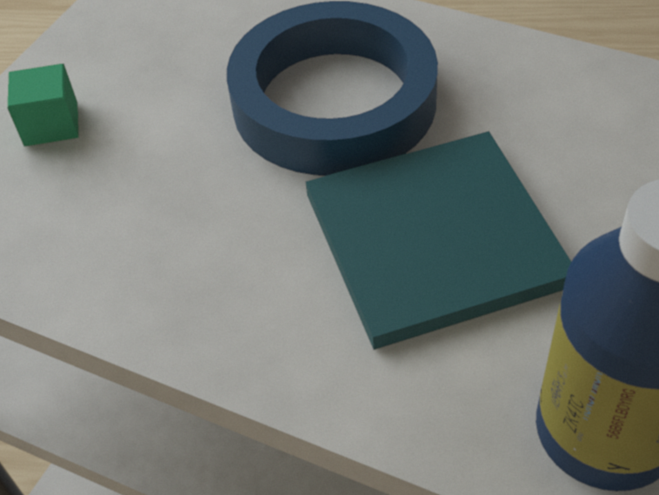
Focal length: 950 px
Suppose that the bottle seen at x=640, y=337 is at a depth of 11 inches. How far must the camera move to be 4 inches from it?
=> 7 inches
